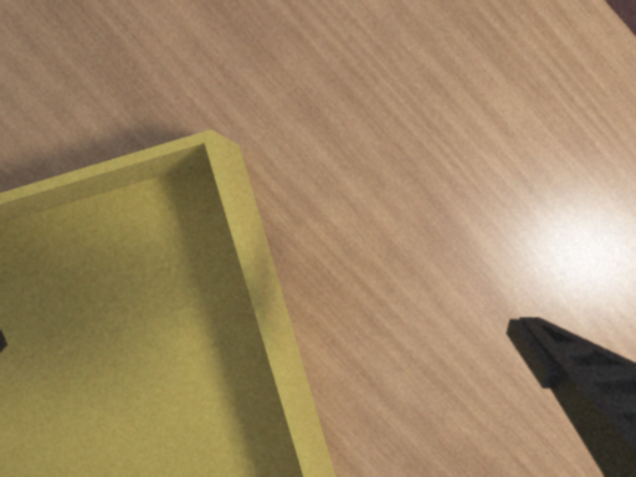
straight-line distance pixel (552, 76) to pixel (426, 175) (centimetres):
6
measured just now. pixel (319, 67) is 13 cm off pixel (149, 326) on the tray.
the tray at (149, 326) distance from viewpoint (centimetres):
18
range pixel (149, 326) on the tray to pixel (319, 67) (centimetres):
13
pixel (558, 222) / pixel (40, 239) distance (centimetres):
22
